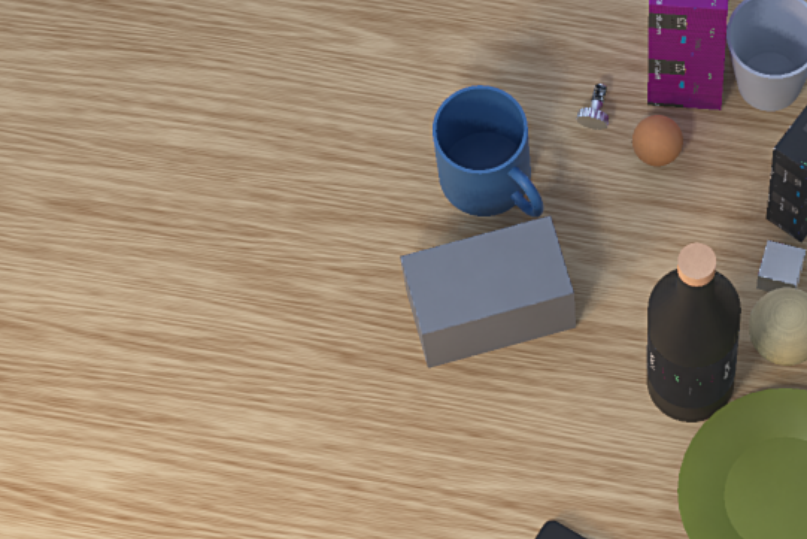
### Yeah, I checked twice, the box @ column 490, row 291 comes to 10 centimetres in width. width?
10 centimetres

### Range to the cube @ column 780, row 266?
216 centimetres

